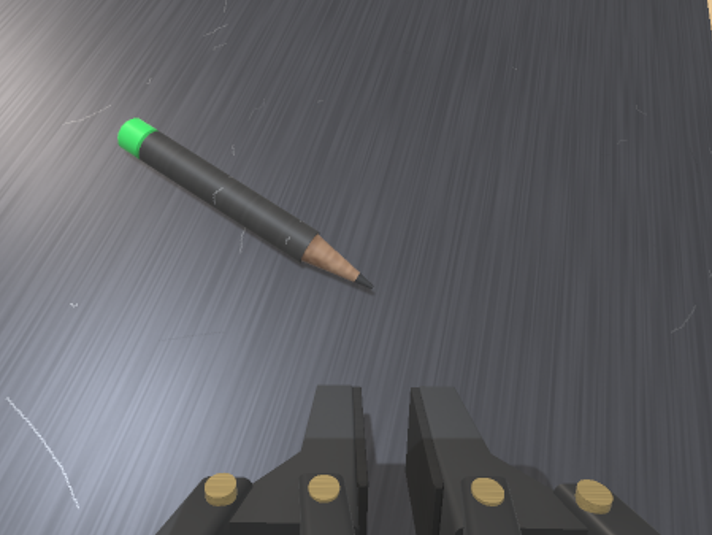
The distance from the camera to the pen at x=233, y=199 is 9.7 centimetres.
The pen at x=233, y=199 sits 9.7 centimetres from the camera.
